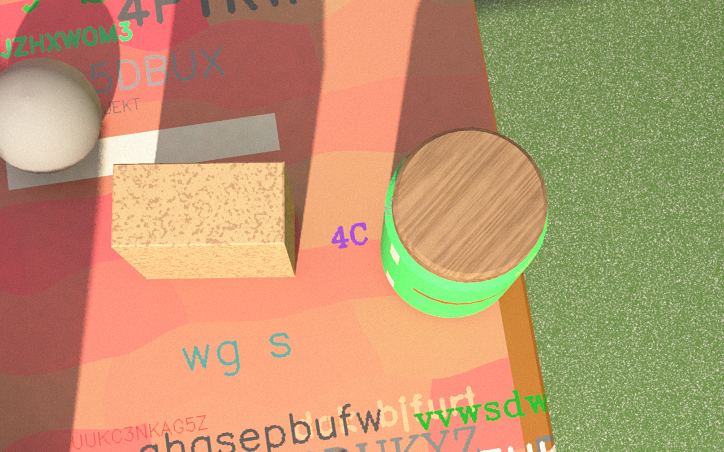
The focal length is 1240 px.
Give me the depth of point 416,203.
Approximately 50.4 centimetres
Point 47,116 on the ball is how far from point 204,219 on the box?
Approximately 10.6 centimetres
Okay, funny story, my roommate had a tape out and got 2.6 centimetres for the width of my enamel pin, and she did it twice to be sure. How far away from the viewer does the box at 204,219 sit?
Approximately 52.7 centimetres
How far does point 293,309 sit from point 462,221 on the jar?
Approximately 14.1 centimetres
